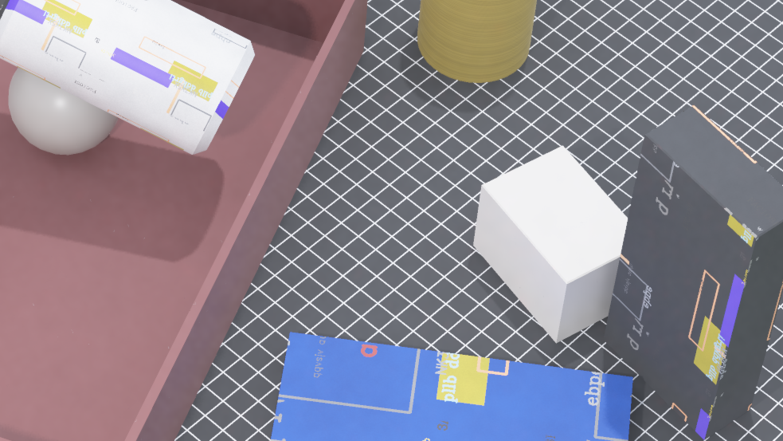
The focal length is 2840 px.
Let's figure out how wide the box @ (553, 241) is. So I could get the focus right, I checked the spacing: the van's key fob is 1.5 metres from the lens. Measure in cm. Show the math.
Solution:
Depth ≈ 165.0 cm
Edges: (502, 175), (610, 302)
Size in the image = √((610 − 502)² + (302 − 175)²) = 167 px
Physical size = depth × size in the image / focal length = 165.0 × 167 / 2840 = 9.7 cm
